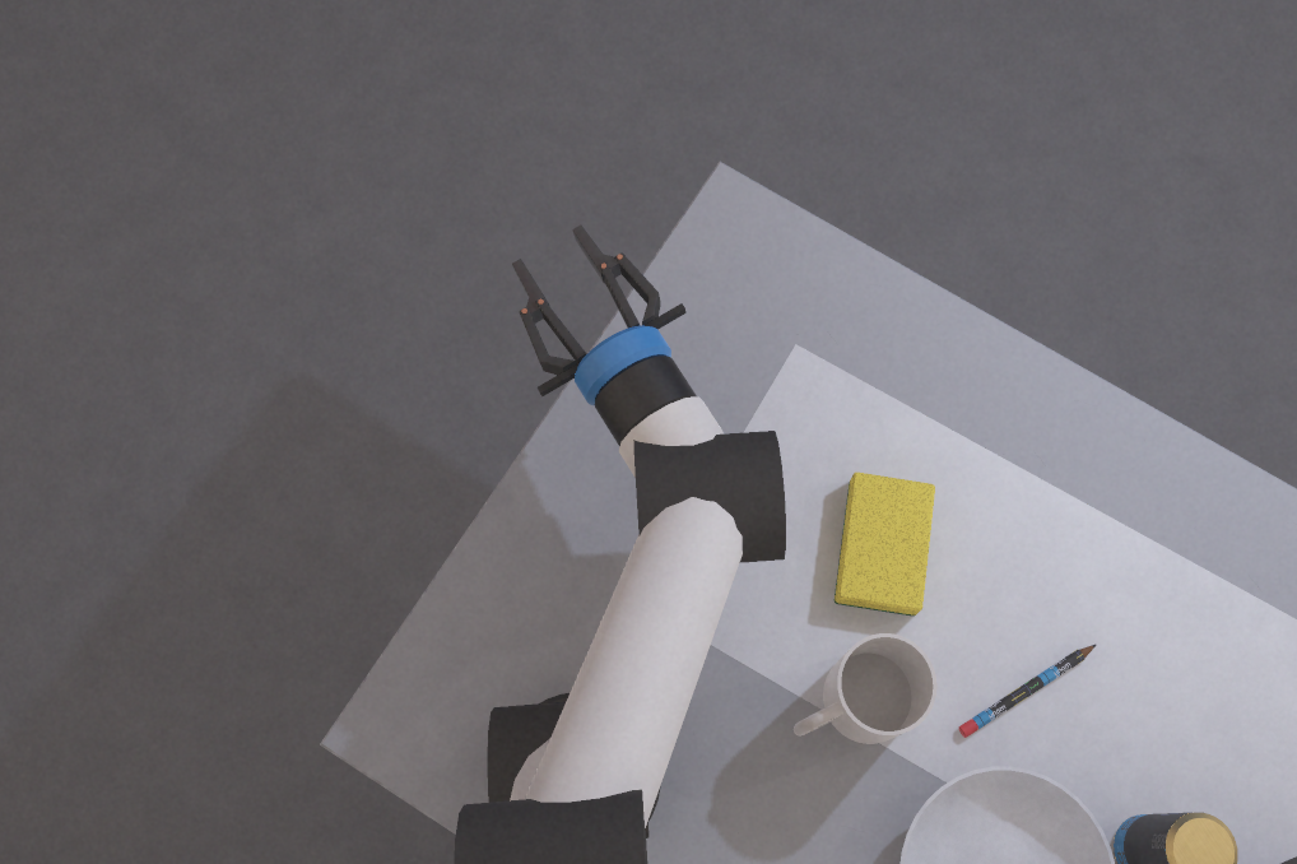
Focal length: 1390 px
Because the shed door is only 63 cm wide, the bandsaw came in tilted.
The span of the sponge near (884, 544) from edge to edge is 7.2 cm.
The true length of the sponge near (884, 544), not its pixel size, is 11.2 cm.
